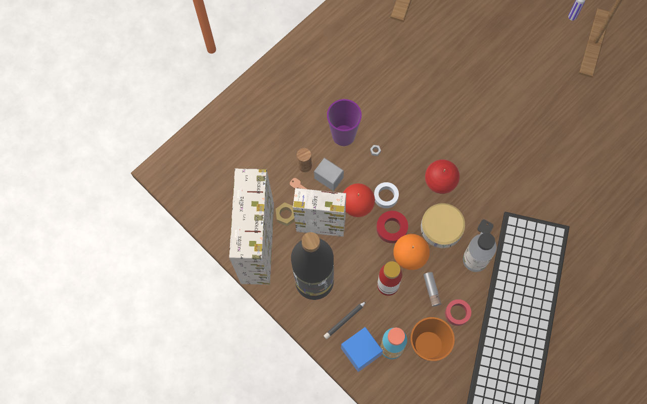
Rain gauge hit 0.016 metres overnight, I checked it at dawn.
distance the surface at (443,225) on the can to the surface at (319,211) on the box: 0.3 metres
